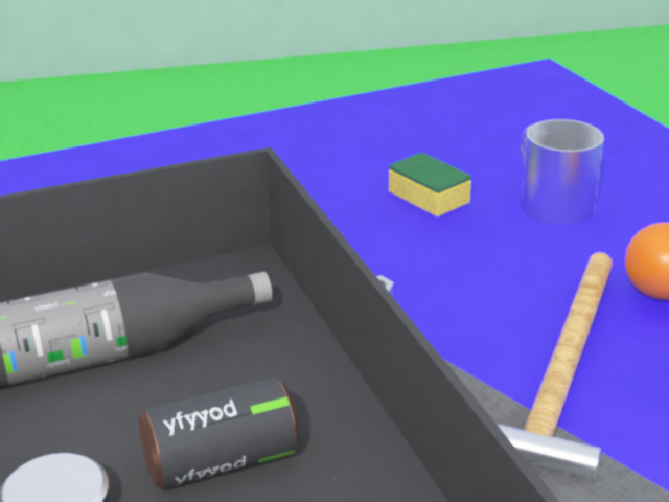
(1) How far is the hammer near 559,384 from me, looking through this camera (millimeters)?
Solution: 998 mm
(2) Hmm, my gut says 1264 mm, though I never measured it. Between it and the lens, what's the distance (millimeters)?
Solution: 998 mm
